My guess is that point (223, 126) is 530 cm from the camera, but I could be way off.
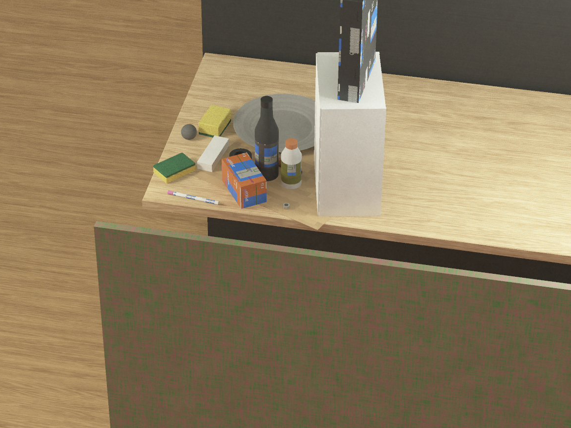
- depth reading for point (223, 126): 451 cm
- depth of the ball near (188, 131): 447 cm
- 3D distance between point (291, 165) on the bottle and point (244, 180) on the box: 13 cm
